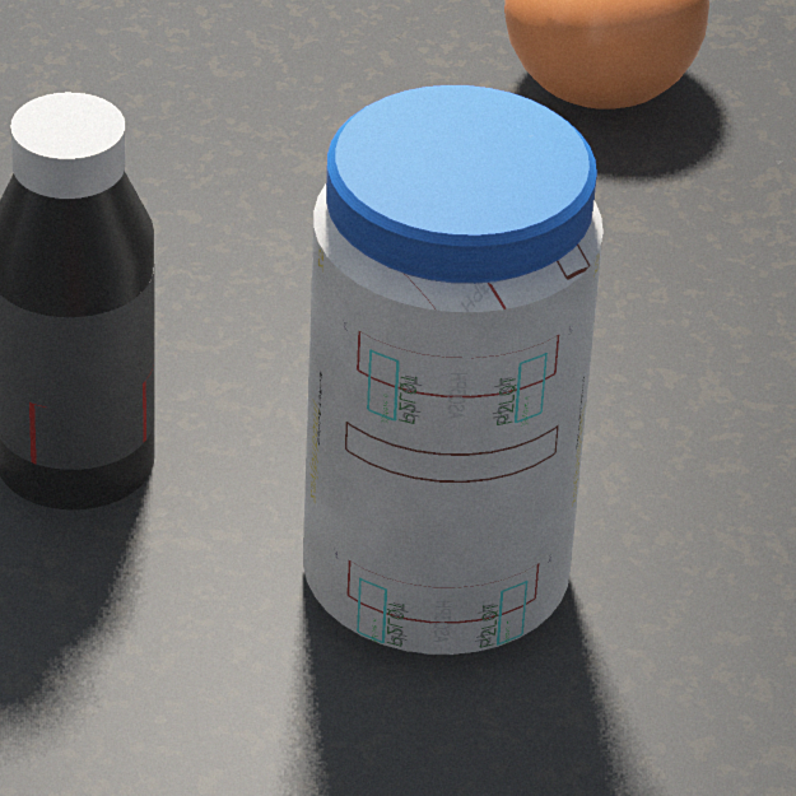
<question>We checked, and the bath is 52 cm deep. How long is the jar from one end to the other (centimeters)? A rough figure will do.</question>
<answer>15 cm</answer>
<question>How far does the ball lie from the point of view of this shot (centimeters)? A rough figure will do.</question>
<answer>107 cm</answer>
